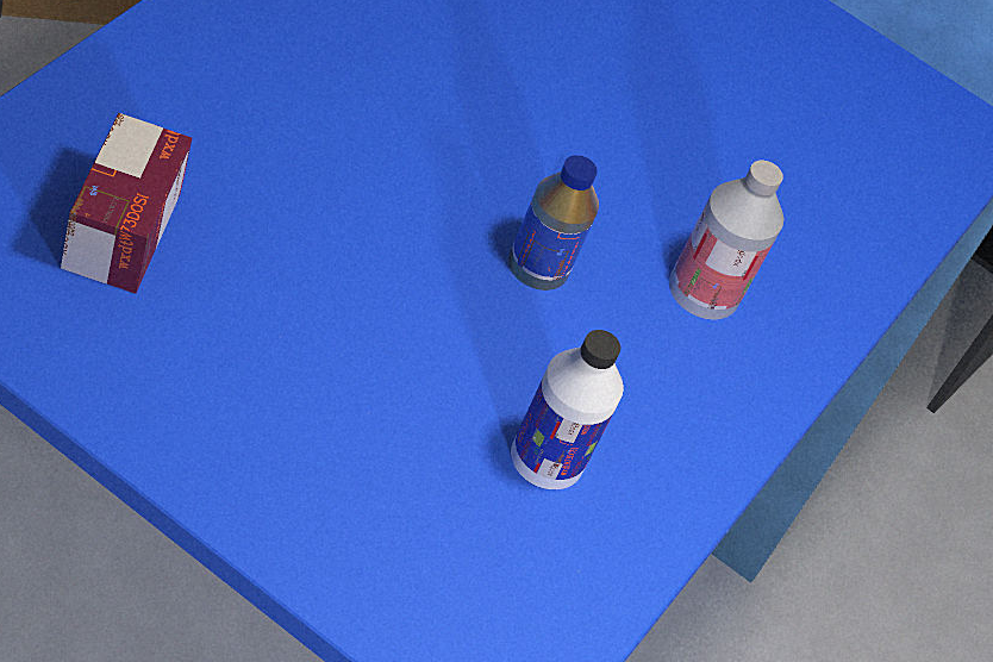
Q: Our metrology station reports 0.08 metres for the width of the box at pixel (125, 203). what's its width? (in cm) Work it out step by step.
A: Physical size: about 8.0 cm (from the question)
Answer: 8.0 cm
